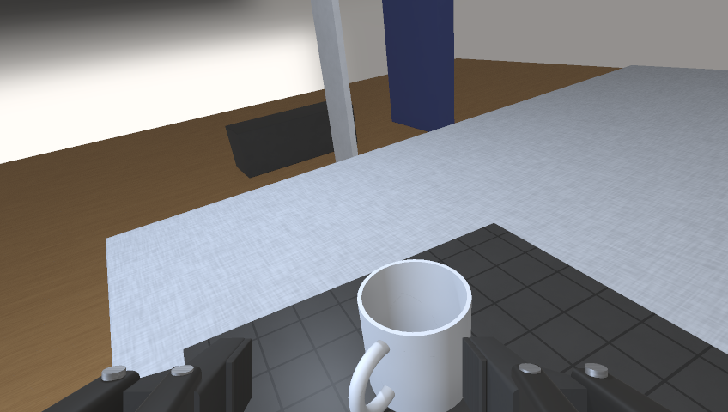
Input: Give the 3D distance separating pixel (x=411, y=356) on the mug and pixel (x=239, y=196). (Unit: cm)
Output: Around 48.2 cm, point to point.
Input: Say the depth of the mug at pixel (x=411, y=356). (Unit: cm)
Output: Approximately 24.5 cm.
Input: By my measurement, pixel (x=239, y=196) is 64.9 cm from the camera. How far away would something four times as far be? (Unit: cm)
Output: It works out to 259.6 cm.
